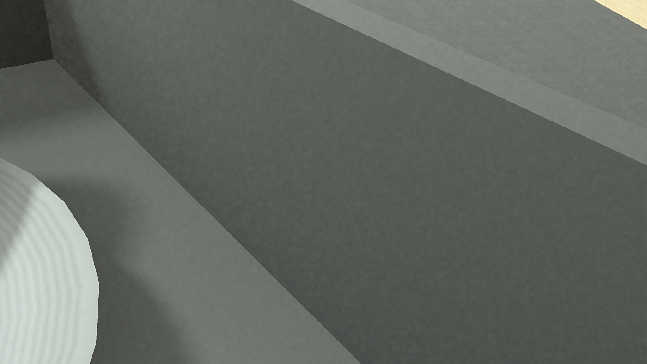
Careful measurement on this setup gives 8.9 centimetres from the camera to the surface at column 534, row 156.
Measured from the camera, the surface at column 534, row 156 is 8.9 centimetres away.
